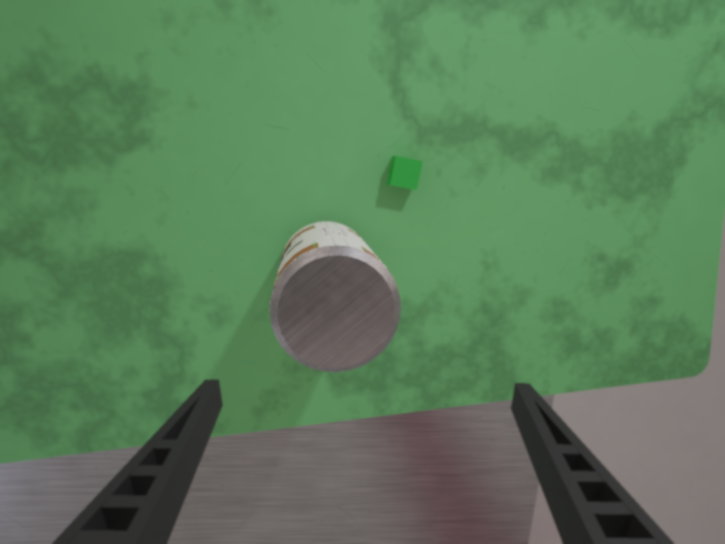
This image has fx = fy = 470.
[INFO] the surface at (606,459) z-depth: 1152 millimetres
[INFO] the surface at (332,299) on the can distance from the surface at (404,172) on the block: 136 millimetres
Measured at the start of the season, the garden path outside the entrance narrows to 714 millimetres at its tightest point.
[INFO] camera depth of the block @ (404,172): 327 millimetres
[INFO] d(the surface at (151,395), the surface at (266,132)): 214 millimetres
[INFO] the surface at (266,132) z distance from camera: 324 millimetres
